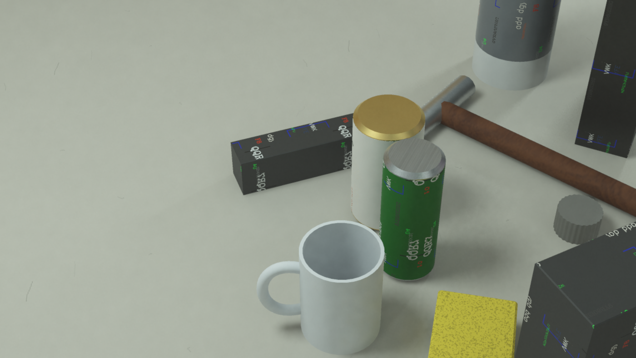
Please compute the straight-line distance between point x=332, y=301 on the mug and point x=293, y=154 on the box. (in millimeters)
223 mm.
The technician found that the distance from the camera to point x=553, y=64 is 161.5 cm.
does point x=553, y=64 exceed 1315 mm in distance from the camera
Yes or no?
Yes.
